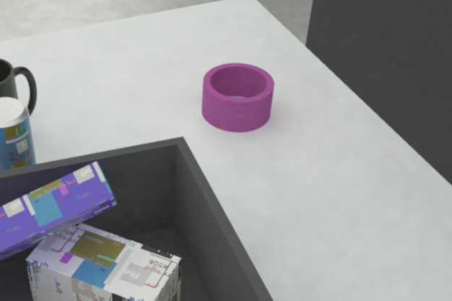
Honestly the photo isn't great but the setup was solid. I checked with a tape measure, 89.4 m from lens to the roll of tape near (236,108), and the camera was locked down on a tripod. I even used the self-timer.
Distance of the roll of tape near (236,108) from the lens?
89.4 m can't be right. It looks like about 89.4 centimetres.
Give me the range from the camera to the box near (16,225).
Estimated at 59.3 centimetres.
